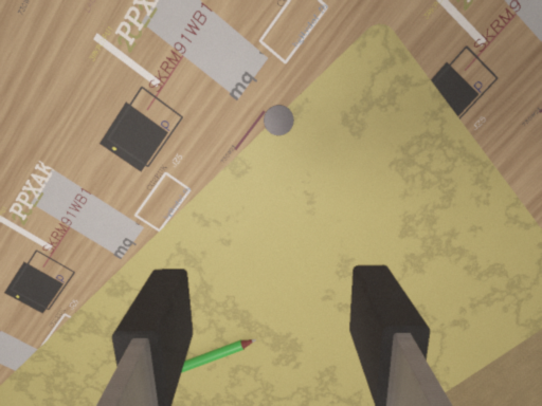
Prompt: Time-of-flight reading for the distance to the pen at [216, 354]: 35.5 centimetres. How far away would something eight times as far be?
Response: 284 centimetres

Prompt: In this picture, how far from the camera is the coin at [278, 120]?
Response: 28.6 centimetres

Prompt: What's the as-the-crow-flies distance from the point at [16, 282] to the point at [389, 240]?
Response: 34.2 centimetres

